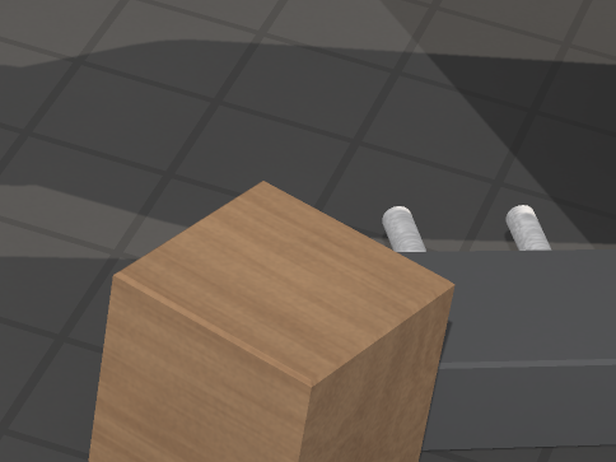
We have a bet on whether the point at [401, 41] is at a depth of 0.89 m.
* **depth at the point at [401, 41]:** 0.54 m
